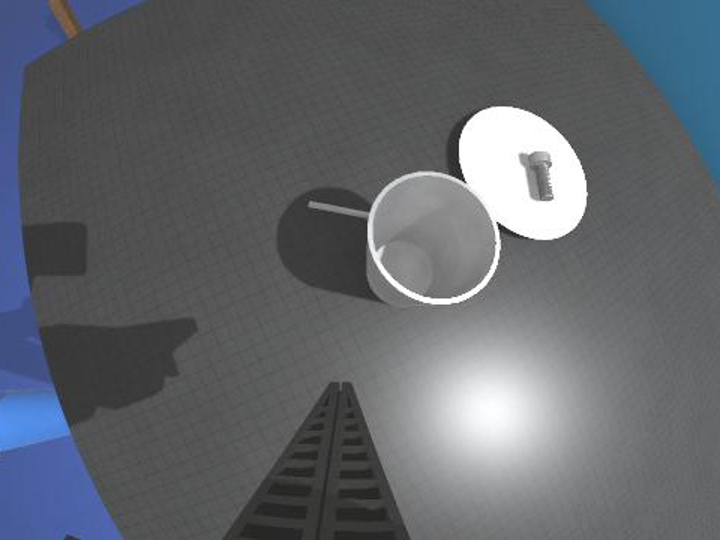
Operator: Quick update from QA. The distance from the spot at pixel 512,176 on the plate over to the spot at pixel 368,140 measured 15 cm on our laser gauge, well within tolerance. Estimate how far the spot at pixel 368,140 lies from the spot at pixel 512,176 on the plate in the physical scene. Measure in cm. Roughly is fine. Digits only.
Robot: 15
